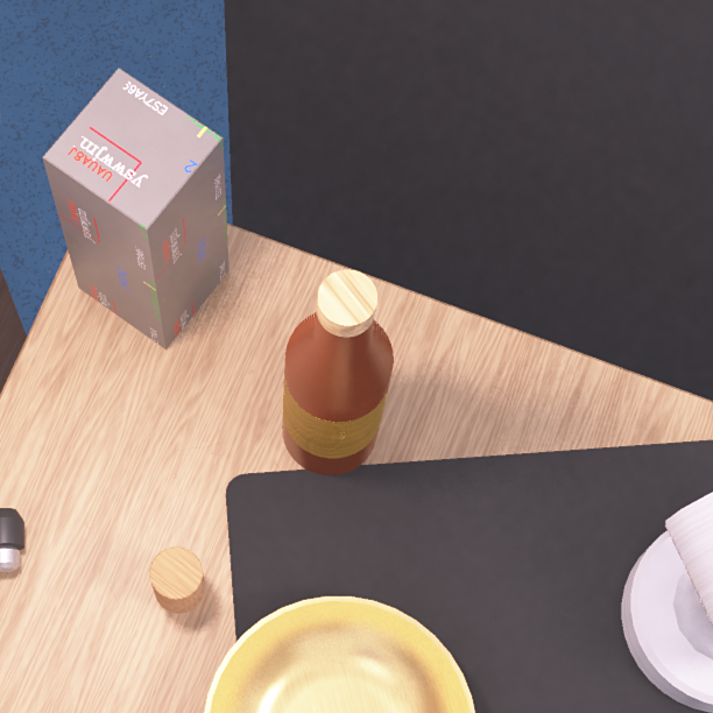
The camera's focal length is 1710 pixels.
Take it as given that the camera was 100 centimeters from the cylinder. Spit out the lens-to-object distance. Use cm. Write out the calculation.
Depth = 100.0 cm (given)
There's nothing to calculate: the depth is 100.0 cm.
